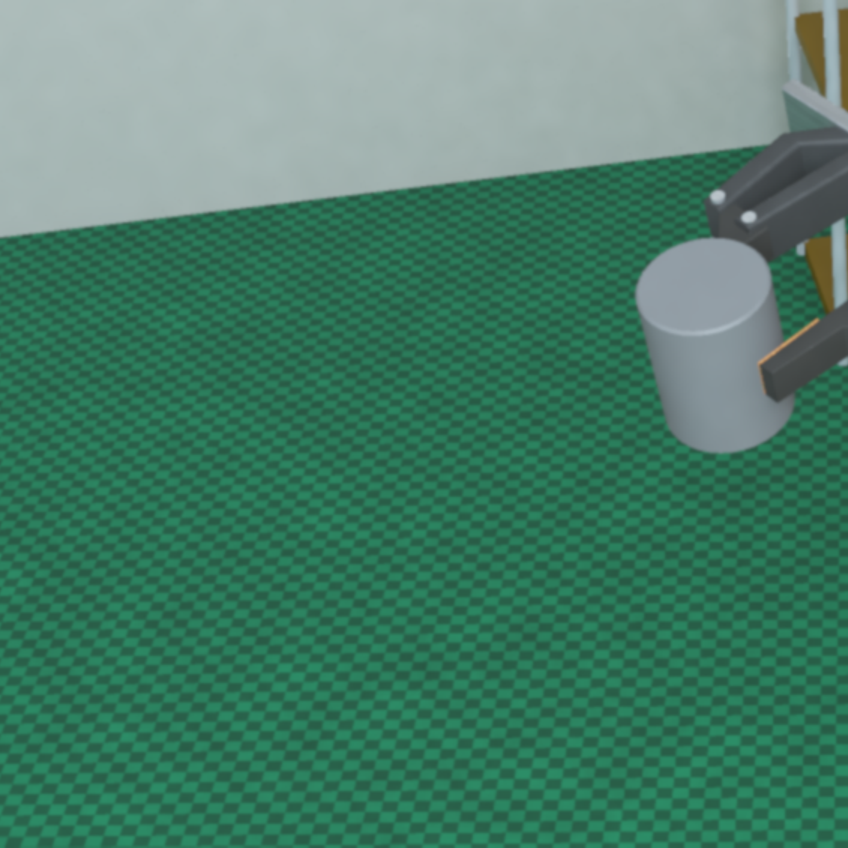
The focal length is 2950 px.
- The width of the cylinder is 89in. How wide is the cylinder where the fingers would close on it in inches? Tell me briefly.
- I think there's been a mix-up: it looks like 1.5in, not 89in.
